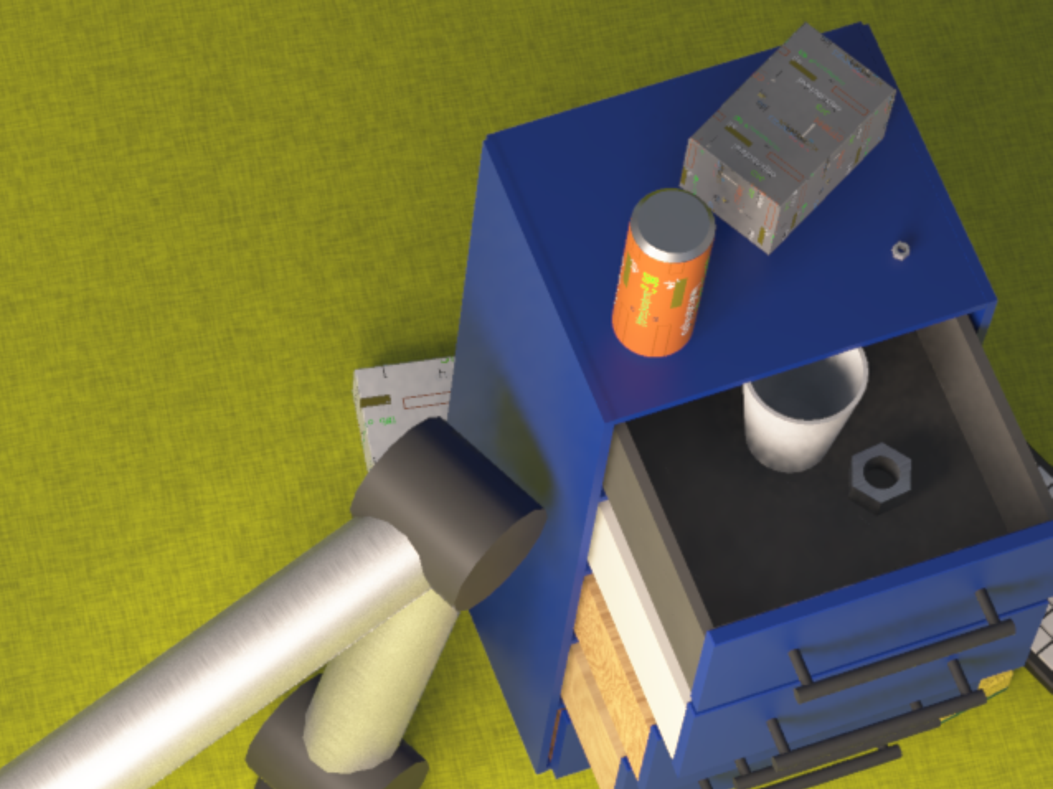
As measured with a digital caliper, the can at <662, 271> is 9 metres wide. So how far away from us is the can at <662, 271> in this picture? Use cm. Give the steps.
9 metres can't be right, so I'll go by the picture.
Actual span ≈ 5.2 cm
Opposite edges: (623, 264), (704, 281)
Apparent span = √((704 - 623)² + (281 - 264)²) = 83 px
Focal length ≈ 4990 px
Depth = focal length · actual span / apparent span = 4990 · 5.2 / 83 = 312.6 cm
